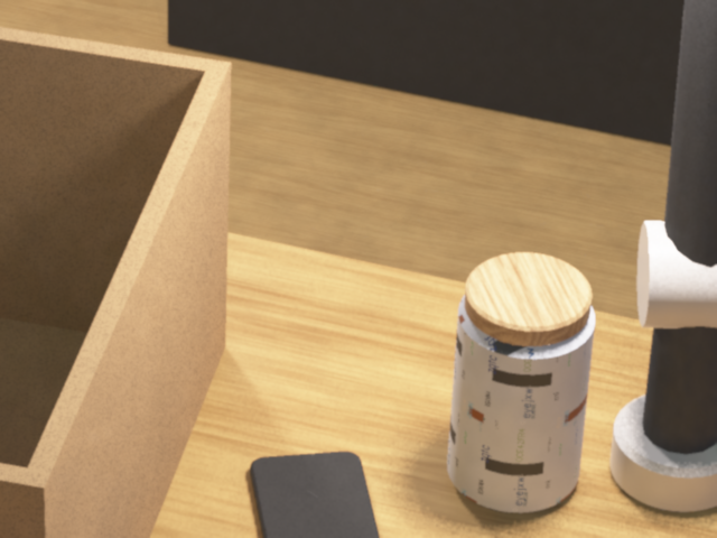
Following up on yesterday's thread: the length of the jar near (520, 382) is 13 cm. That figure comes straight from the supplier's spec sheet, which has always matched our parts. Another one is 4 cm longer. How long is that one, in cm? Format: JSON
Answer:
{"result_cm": 17}
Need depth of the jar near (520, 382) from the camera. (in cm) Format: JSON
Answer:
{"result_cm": 169}
